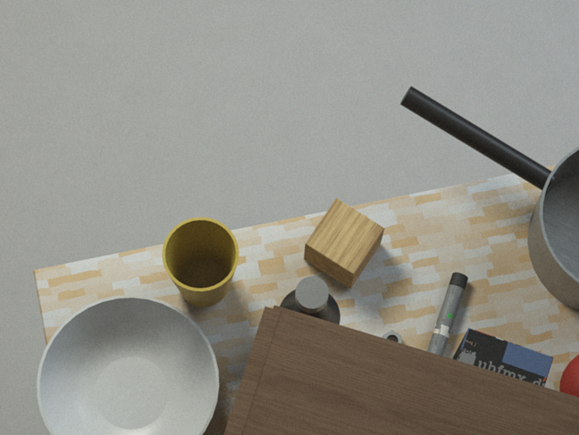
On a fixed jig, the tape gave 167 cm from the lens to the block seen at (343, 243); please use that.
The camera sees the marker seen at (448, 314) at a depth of 169 cm.
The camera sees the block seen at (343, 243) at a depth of 167 cm.
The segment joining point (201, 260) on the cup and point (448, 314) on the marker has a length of 26 cm.
